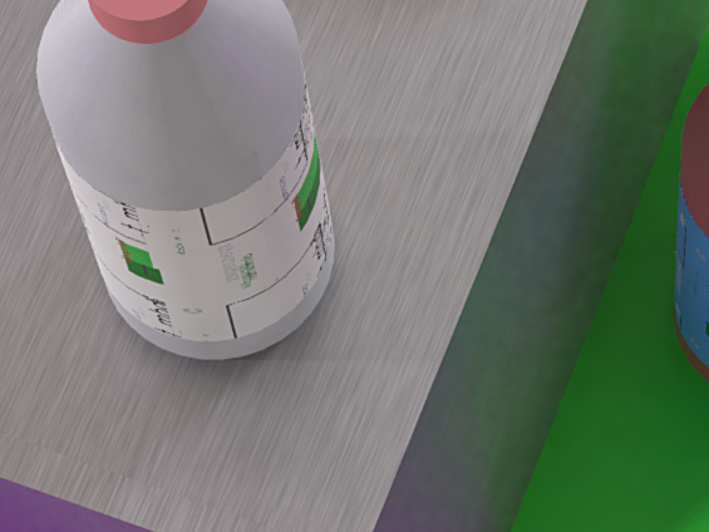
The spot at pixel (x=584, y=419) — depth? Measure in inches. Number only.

51.1

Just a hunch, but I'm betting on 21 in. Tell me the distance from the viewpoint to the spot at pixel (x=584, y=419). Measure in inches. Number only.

51.1

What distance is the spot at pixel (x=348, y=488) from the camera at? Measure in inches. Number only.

39.7

